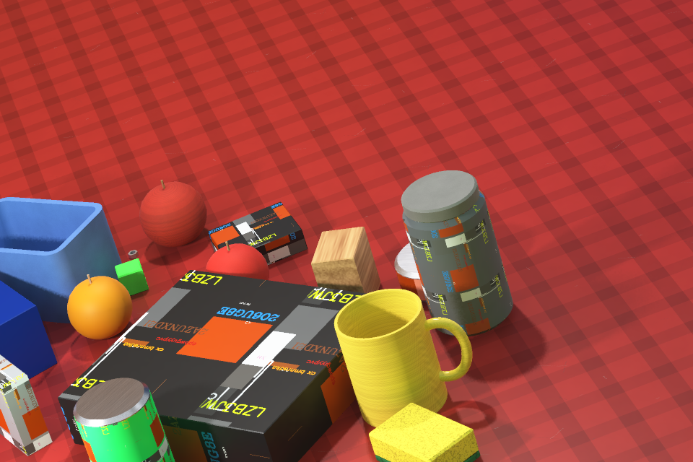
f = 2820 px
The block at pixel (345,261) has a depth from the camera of 2.8 m.
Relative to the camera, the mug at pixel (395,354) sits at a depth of 2.61 m.
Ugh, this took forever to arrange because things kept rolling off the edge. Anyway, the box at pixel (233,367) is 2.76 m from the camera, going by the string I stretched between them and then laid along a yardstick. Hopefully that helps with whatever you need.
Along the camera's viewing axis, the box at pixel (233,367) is 2.76 m out.
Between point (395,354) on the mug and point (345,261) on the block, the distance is 0.22 m.
